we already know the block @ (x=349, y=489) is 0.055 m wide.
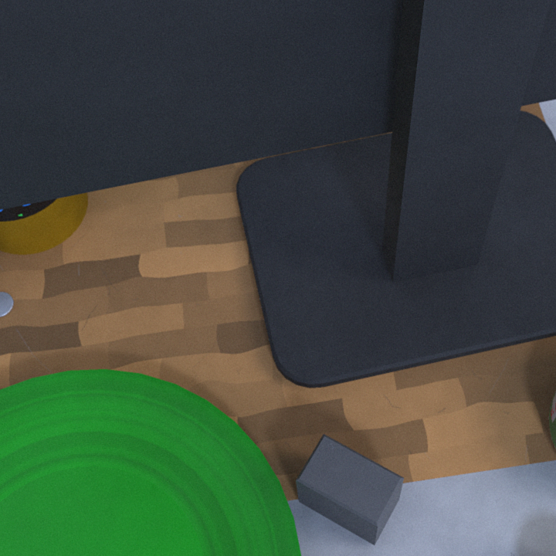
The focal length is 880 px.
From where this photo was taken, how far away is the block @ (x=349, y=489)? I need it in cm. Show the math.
Real size ~ 5.5 cm (from the question)
Endpoints: (305, 464), (391, 513)
Apparent size = sqrt((391 - 305)**2 + (513 - 464)**2) = 99 px
Depth = focal length * real size / apparent size = 880 * 5.5 / 99 = 48.9 cm
